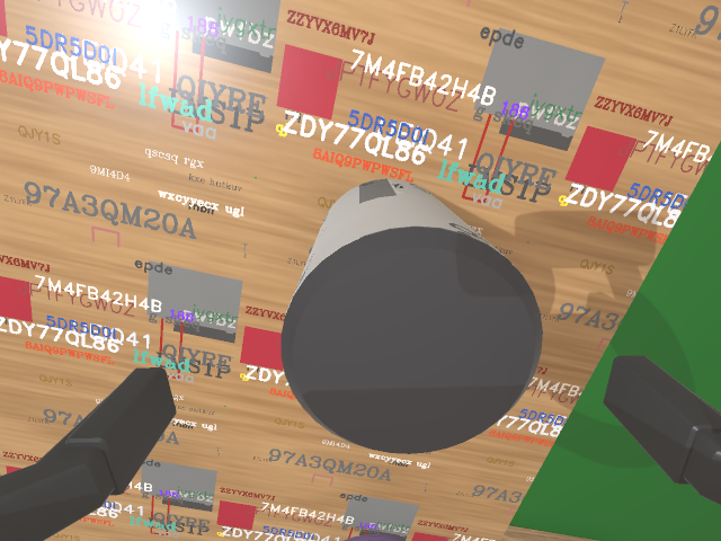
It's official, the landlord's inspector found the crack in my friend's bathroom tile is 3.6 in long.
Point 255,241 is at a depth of 8 in.
